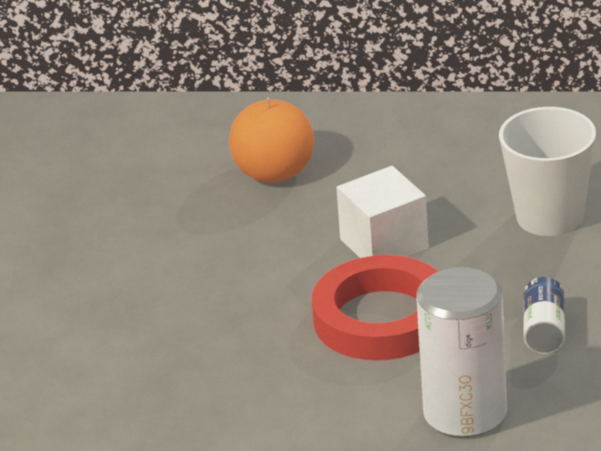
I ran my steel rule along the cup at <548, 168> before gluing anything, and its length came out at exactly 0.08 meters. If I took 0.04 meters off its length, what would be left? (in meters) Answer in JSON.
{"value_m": 0.04}

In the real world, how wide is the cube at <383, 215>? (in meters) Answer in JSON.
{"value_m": 0.06}

